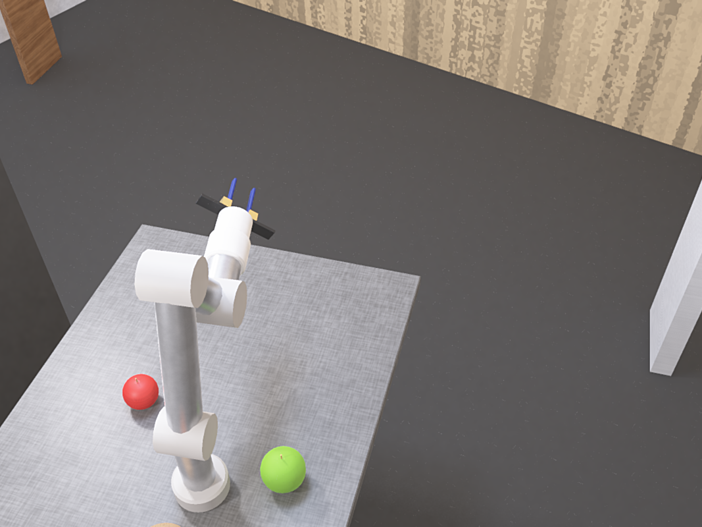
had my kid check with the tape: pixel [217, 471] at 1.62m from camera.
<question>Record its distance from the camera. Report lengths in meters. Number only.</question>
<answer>1.62</answer>
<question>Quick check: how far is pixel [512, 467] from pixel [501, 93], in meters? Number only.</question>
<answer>2.52</answer>
